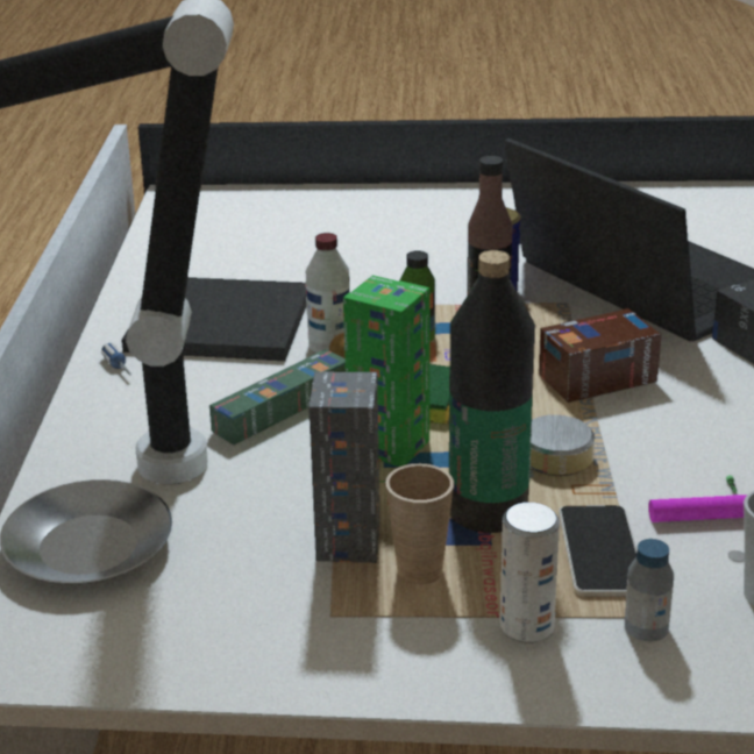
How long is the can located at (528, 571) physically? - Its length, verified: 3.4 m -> About 0.14 m, going by the photo. Is 3.4 m a typo?
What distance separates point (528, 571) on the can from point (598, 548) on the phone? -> Roughly 0.19 m.
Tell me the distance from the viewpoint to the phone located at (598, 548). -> The depth is 1.53 m.
